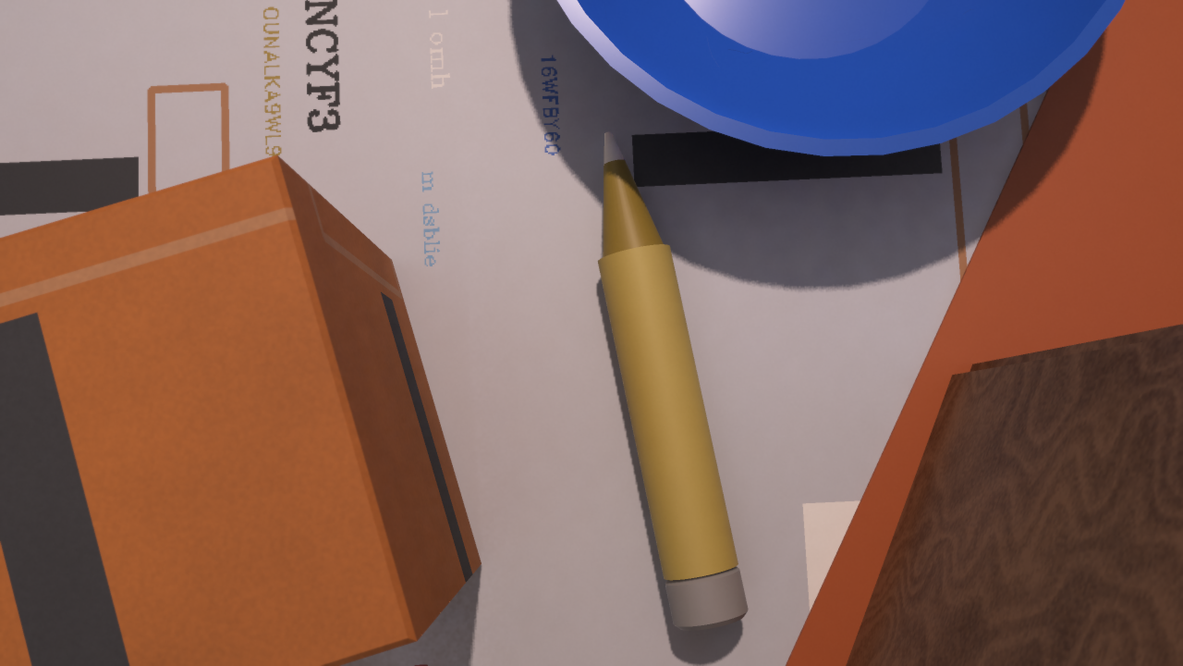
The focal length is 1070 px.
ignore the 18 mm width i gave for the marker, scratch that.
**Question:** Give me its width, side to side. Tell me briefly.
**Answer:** Around 14 mm across.

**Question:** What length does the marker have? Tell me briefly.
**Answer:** Probably 96 mm.

